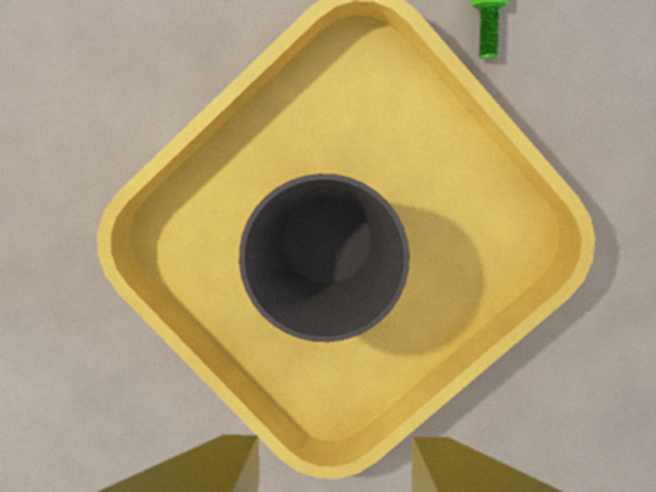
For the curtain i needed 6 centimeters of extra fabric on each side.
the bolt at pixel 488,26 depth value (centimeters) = 37.7
